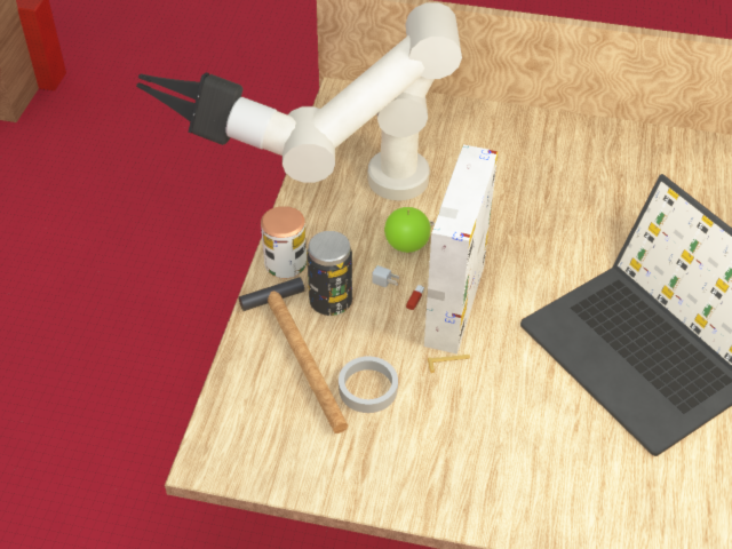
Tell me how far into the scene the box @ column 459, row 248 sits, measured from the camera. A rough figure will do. 5 feet.
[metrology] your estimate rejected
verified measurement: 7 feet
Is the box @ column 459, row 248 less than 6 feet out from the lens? No.
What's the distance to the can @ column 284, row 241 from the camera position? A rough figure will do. 8 feet.
